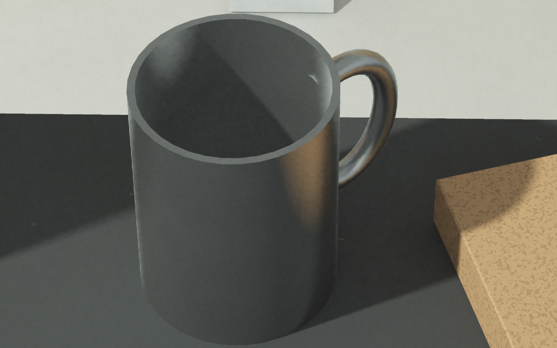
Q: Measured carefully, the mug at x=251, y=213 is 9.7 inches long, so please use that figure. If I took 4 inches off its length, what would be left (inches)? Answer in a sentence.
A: That would be 5.7 inches.
